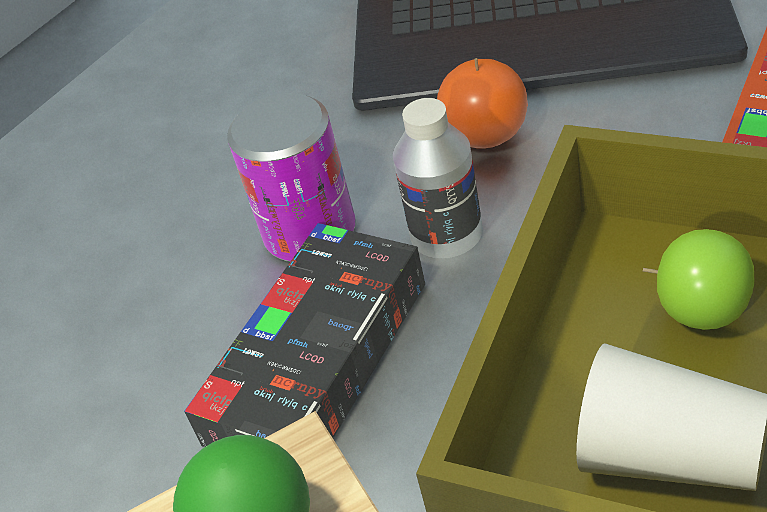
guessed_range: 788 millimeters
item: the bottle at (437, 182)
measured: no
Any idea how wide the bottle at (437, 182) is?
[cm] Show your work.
Distance ≈ 77.7 cm
Opposite edges: (398, 184), (474, 171)
Size in pixels = √((474 - 398)² + (184 - 171)²) = 77 px
Focal length ≈ 1100 px
Real size = distance × size in pixels / focal length = 77.7 × 77 / 1100 = 5.4 cm
